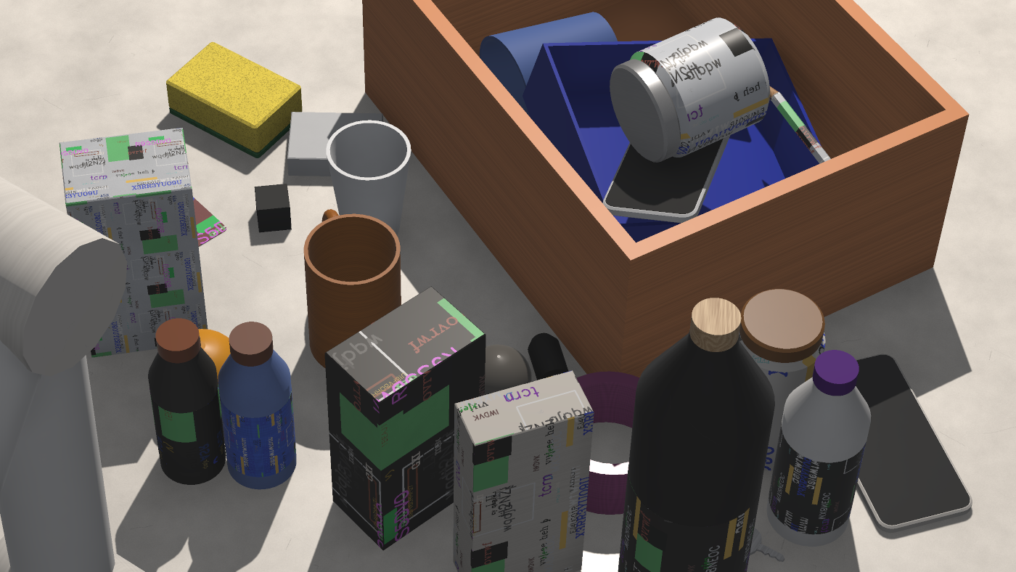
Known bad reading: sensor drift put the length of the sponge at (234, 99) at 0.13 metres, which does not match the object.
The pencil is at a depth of 1.86 metres.
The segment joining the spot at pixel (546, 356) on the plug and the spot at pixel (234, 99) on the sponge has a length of 0.37 metres.
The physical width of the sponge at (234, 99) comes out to 0.07 metres.
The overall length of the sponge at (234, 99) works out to 0.1 metres.
